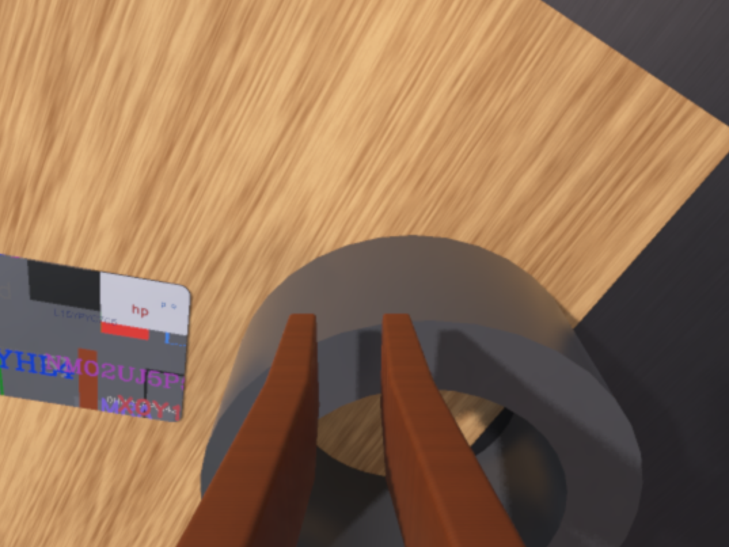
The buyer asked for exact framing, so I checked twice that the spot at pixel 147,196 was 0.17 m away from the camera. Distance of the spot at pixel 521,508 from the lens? 0.181 m
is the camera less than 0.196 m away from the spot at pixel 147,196 yes
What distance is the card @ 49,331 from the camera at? 0.189 m
